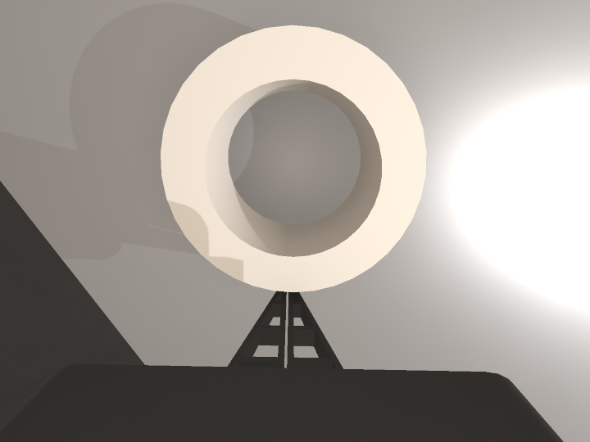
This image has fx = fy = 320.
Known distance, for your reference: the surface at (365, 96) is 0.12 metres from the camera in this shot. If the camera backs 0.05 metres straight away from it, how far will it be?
It works out to 0.17 metres.
